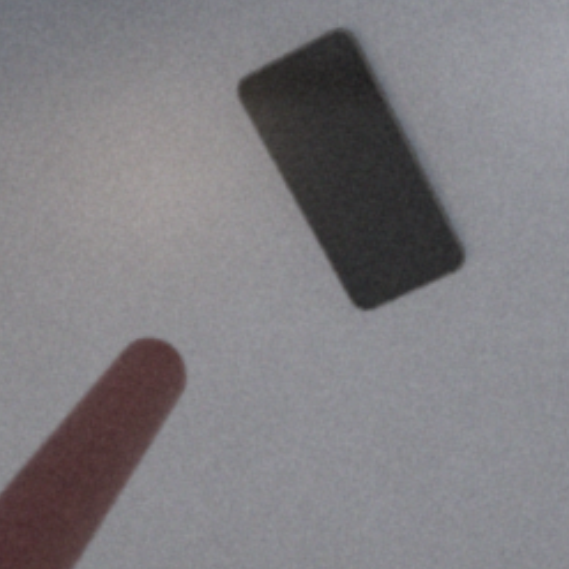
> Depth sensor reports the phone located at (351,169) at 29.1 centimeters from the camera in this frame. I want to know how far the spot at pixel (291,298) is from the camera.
32.3 centimeters
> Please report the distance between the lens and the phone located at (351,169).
29.1 centimeters
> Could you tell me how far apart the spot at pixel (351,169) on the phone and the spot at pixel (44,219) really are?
13.5 centimeters
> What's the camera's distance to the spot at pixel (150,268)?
33.2 centimeters
